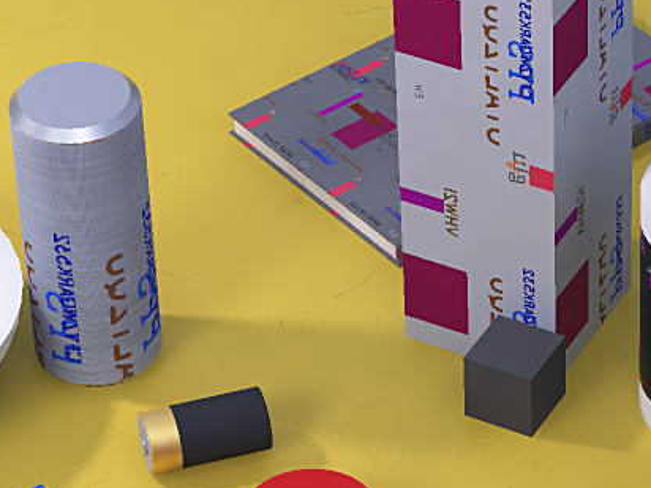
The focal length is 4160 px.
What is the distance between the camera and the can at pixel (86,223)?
about 5 feet

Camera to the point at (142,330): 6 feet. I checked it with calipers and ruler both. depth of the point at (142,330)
6 feet

